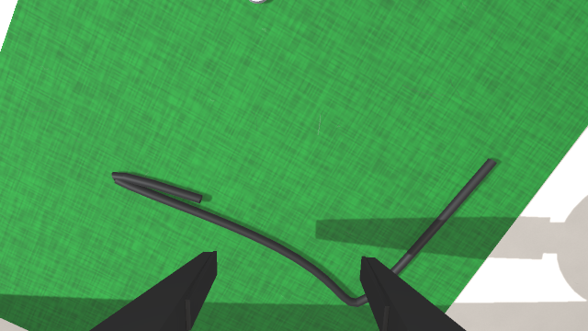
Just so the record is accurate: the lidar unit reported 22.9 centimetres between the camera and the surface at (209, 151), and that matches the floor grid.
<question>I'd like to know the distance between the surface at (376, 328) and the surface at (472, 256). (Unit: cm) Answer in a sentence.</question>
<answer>From the surface at (376, 328) to the surface at (472, 256) it is 10.6 centimetres.</answer>
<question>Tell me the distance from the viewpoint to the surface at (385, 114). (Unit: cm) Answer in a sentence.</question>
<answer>The z-distance from the camera to the surface at (385, 114) is 22.2 centimetres.</answer>
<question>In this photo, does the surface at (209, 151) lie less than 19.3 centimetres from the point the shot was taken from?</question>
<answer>No</answer>
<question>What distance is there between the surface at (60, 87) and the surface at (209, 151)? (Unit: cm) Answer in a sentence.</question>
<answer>The vector from the surface at (60, 87) to the surface at (209, 151) has a length of 12.3 centimetres.</answer>
